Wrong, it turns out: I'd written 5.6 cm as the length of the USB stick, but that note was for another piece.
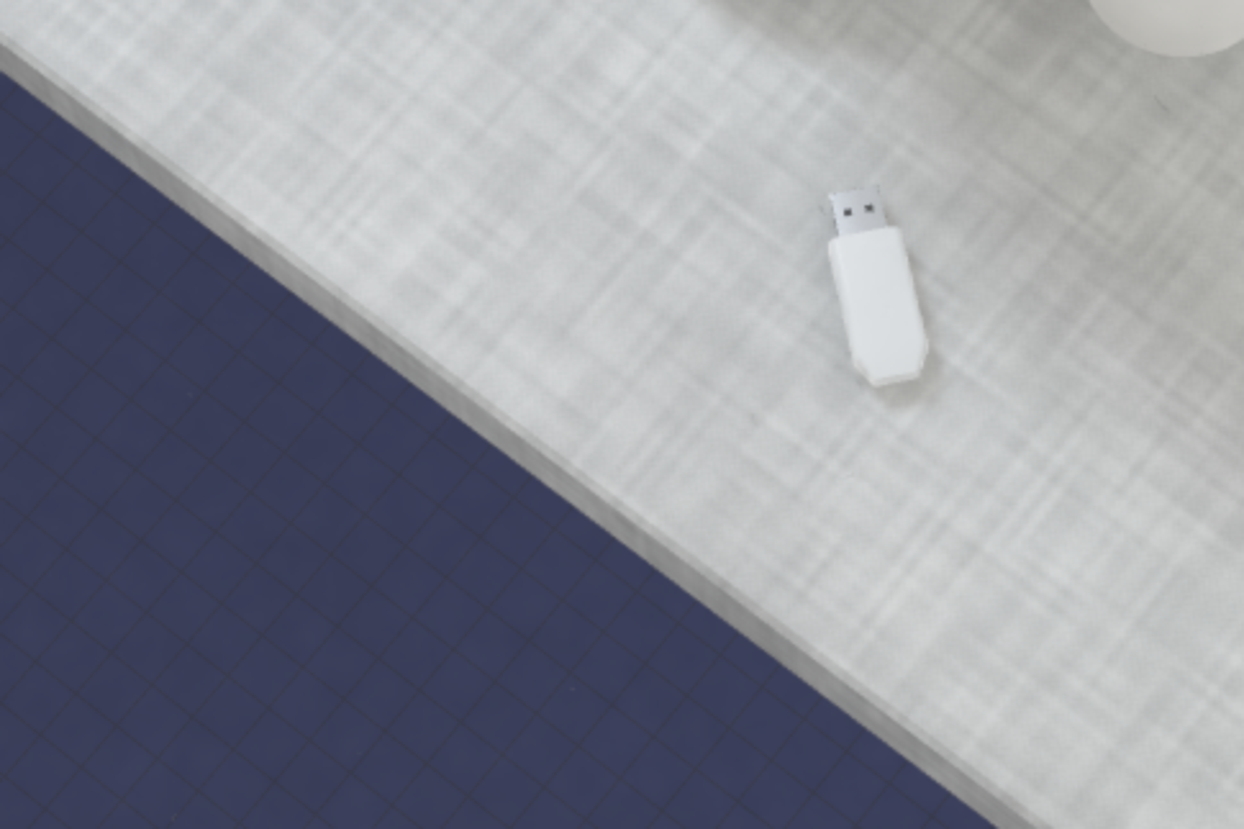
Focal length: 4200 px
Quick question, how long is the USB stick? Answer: 4.9 cm.
